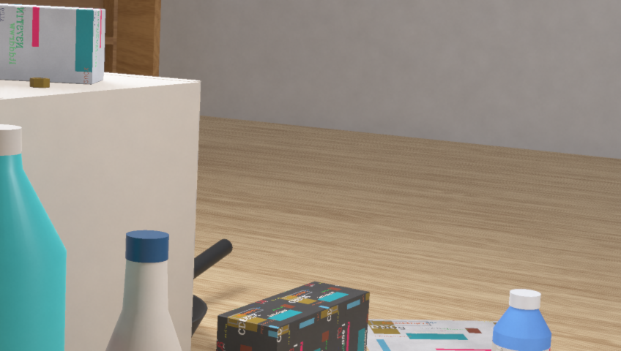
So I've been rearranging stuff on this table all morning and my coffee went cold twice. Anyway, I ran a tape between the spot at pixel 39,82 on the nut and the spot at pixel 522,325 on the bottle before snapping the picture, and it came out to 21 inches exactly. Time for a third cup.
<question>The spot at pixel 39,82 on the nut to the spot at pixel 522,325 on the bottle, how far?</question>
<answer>21 inches</answer>
